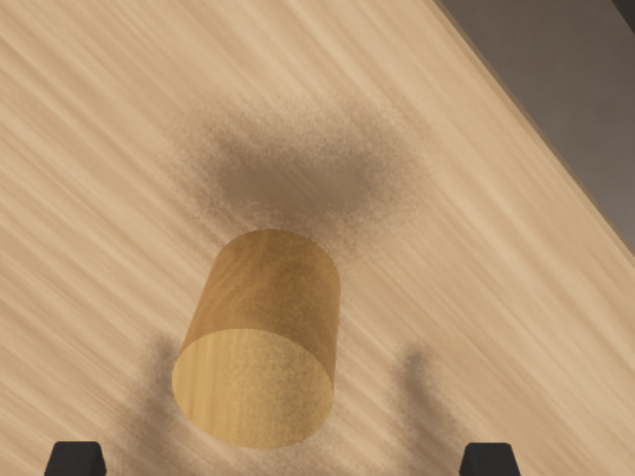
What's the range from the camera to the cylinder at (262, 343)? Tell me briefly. The depth of the cylinder at (262, 343) is 16.7 centimeters.
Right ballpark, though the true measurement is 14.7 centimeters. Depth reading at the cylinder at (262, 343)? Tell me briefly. The depth of the cylinder at (262, 343) is 14.7 centimeters.
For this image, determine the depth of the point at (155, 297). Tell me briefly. The point at (155, 297) sits 19.9 centimeters from the camera.
